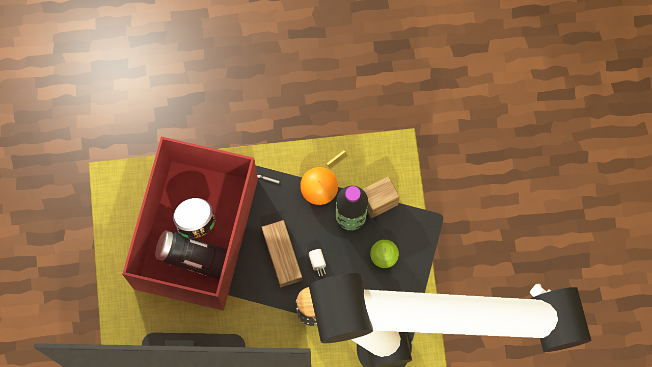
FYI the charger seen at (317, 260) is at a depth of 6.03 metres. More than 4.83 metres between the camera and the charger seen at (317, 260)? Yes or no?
yes
